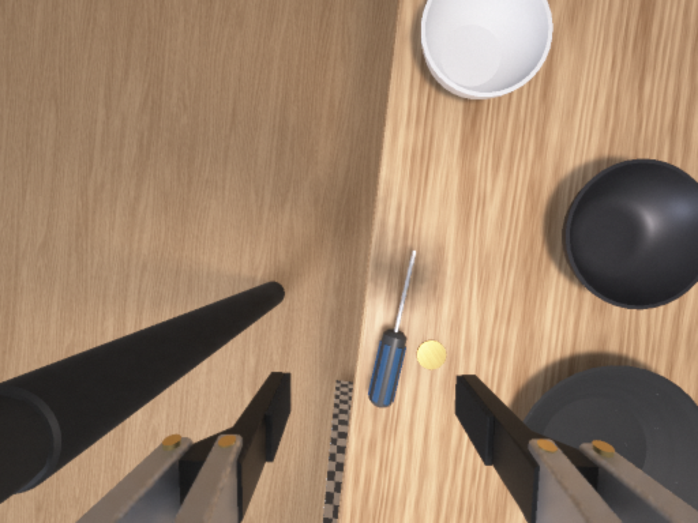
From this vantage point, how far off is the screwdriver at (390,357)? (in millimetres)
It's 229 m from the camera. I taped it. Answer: I think there's been a mix-up: it looks like 229 millimetres, not 229 m.
